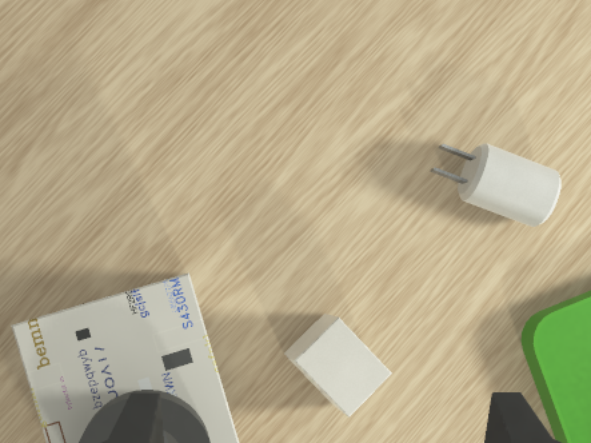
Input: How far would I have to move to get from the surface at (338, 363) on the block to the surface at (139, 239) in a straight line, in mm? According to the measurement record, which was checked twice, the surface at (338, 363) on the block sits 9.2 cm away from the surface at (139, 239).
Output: 92 millimetres
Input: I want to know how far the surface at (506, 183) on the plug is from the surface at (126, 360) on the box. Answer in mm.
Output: 160 millimetres
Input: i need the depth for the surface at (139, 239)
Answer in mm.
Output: 317 millimetres
